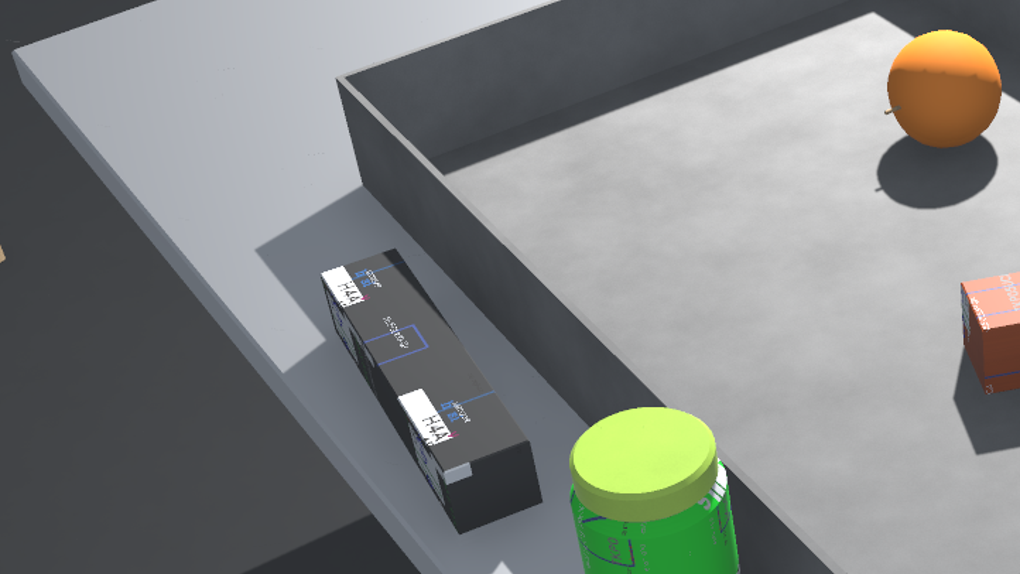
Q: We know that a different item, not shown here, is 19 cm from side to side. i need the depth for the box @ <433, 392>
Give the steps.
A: Actual size ≈ 5.1 cm
Opposite edges: (387, 414), (473, 362)
Size in pixels = √((473 − 387)² + (414 − 362)²) = 100 px
Focal length ≈ 2060 px
Distance = focal length × actual size / size in pixels = 2060 × 5.1 / 100 = 105.1 cm
